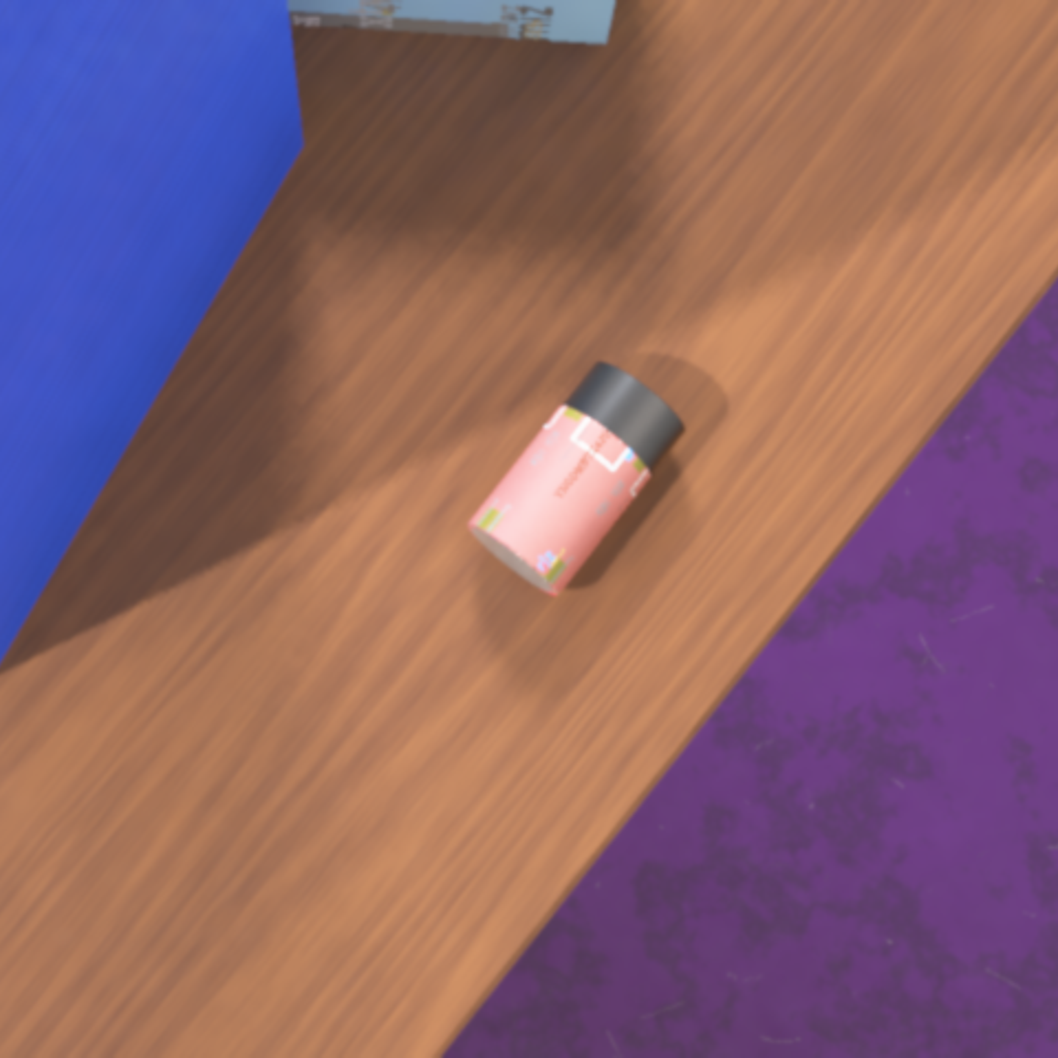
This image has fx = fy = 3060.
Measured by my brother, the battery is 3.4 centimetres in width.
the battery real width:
3.4 centimetres
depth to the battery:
93.7 centimetres
